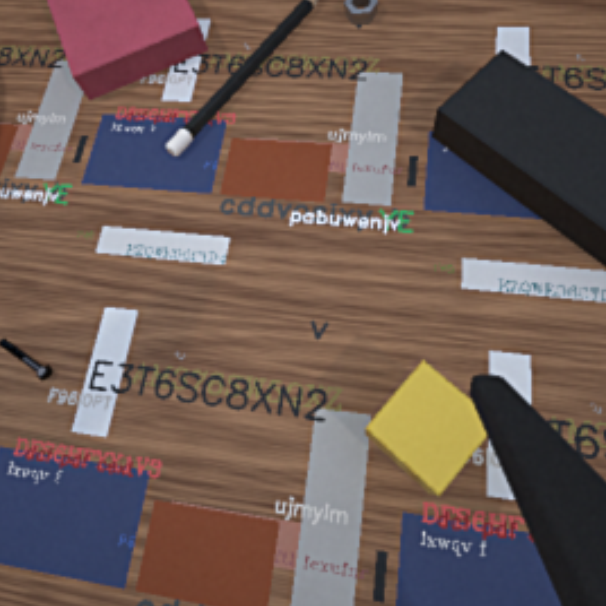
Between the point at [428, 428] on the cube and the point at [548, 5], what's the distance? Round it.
24 centimetres
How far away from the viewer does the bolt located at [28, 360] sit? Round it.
25 centimetres
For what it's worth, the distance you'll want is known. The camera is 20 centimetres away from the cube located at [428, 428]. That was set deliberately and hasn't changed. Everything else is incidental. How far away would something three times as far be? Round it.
60 centimetres
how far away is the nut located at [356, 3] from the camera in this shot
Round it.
30 centimetres
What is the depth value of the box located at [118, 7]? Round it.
29 centimetres
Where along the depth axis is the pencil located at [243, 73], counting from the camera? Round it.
28 centimetres
